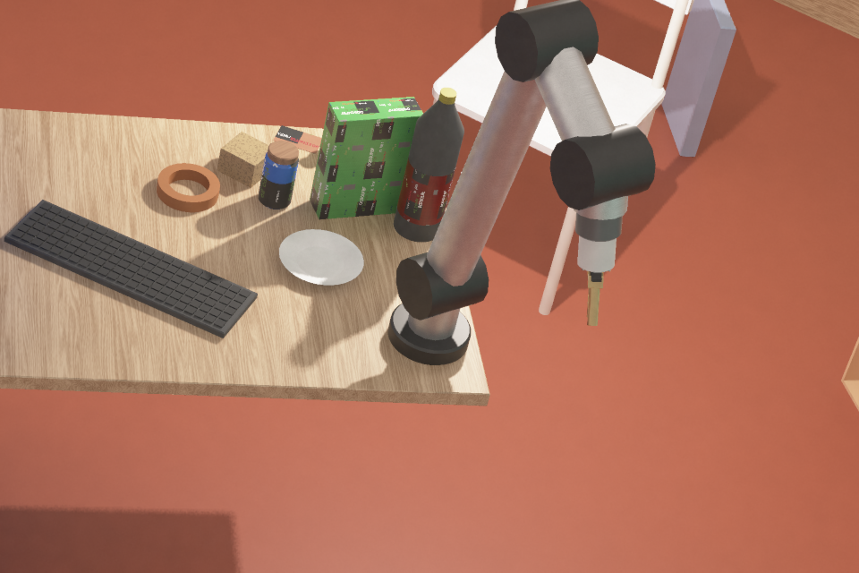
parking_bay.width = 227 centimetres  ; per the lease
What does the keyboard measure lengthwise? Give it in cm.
43 centimetres
